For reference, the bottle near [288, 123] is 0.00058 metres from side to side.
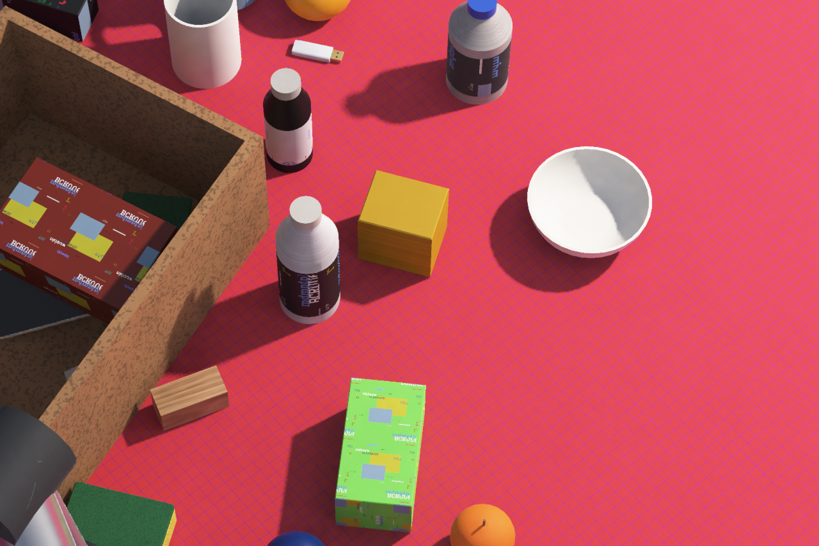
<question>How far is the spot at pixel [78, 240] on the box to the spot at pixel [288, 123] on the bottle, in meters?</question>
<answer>Around 0.25 metres, point to point.</answer>
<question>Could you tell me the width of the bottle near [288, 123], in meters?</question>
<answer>About 0.05 metres, going by the photo. Is 0.00058 metres a typo?</answer>
